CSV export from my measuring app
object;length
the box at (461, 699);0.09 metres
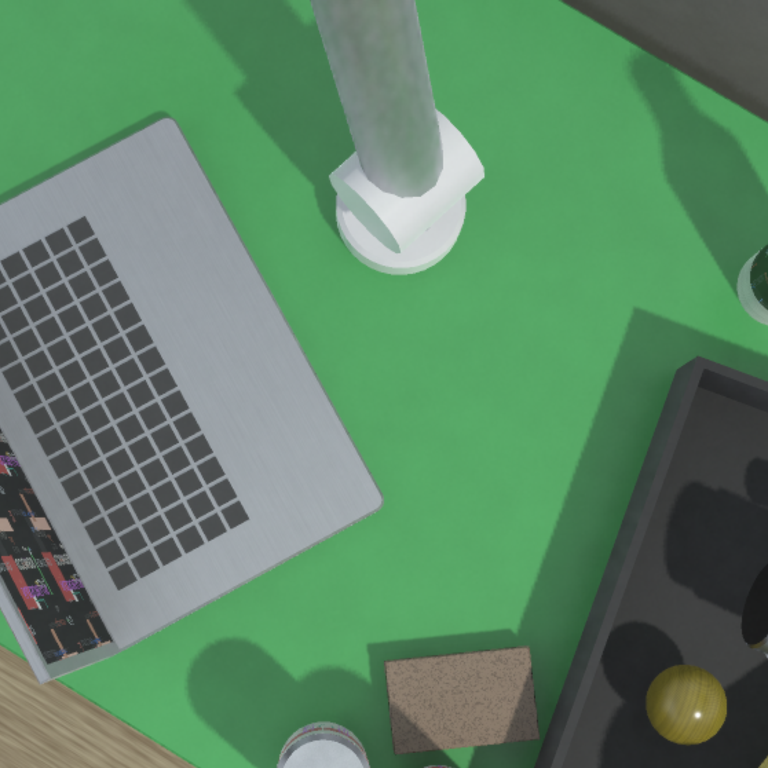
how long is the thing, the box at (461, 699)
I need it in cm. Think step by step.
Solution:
Physical size = 9.0 cm (as stated)
So the length is 9.0 cm.
